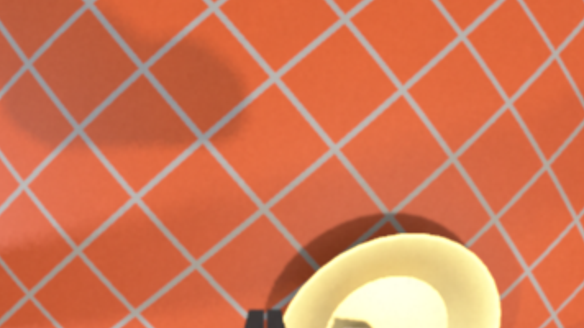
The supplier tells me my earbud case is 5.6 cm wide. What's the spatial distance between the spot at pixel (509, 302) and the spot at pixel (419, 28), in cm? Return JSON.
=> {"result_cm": 22.1}
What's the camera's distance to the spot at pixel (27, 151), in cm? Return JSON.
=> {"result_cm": 26.5}
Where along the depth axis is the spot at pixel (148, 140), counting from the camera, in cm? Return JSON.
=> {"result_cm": 27.2}
